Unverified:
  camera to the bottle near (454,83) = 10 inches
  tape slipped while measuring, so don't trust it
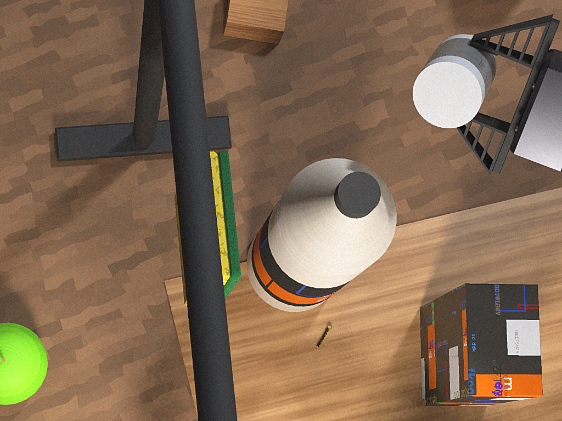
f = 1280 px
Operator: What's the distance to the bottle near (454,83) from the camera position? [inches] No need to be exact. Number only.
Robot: 34
